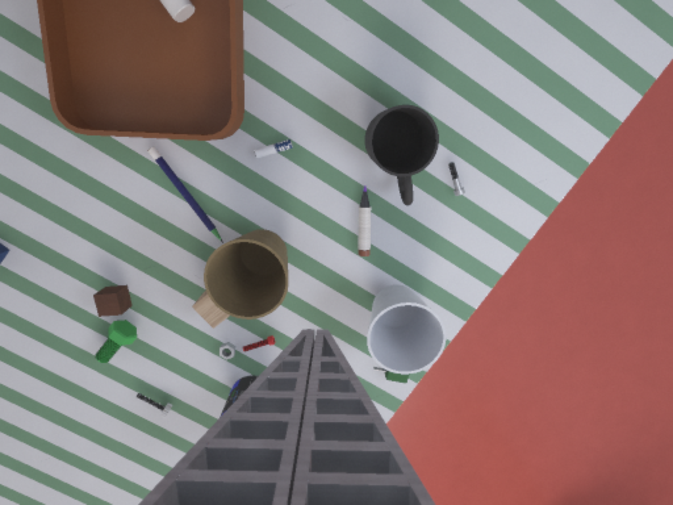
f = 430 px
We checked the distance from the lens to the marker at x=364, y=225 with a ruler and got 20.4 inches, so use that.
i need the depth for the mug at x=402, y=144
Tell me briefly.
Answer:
The camera sees the mug at x=402, y=144 at a depth of 19.8 inches.
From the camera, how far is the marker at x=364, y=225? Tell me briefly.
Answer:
The z-distance from the camera to the marker at x=364, y=225 is 20.4 inches.
